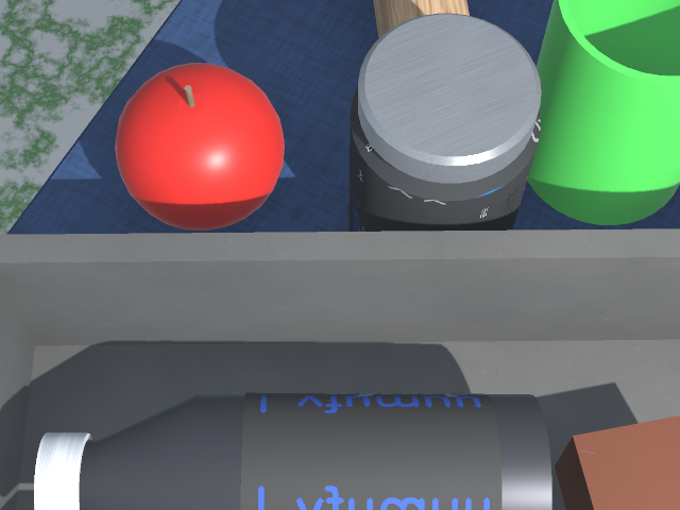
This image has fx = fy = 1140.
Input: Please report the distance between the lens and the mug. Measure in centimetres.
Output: 39.1 cm
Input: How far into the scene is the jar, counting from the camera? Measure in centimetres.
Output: 35.6 cm
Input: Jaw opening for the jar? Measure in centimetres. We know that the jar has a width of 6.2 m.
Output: That 6.2 m doesn't fit this picture. I'd estimate 6.2 cm.
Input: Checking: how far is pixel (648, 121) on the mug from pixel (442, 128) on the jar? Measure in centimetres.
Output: 8.1 cm
